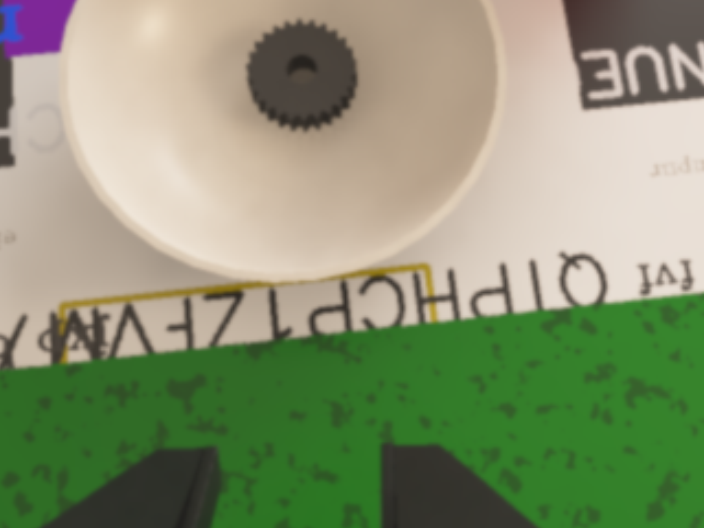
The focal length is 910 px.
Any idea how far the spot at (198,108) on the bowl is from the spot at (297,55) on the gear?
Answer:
Approximately 42 millimetres.
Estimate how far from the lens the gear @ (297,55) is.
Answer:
Approximately 344 millimetres.
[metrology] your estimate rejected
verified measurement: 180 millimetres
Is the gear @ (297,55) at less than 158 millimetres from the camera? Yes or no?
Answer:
No.
